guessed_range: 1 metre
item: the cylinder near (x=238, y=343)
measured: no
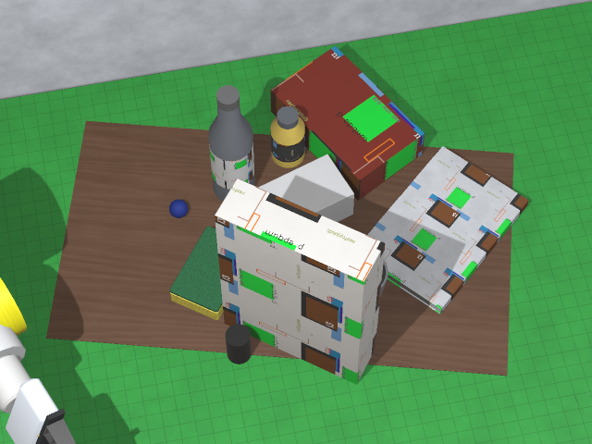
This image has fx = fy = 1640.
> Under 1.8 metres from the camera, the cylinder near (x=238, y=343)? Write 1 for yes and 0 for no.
0
